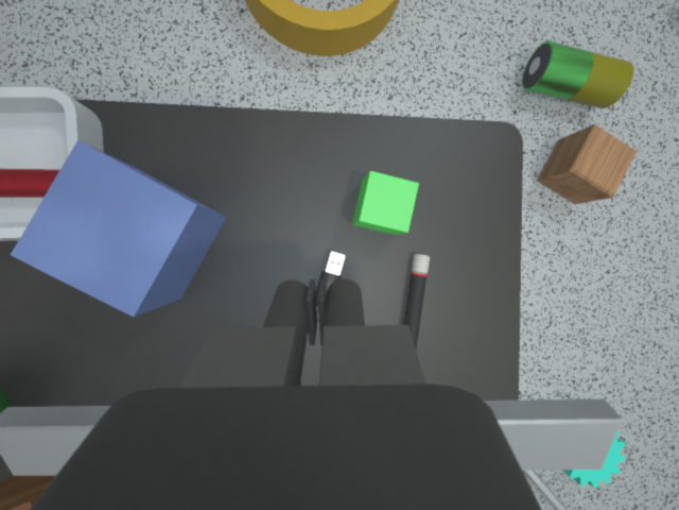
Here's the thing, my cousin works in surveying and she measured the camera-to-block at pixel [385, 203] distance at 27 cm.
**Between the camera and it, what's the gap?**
27 cm

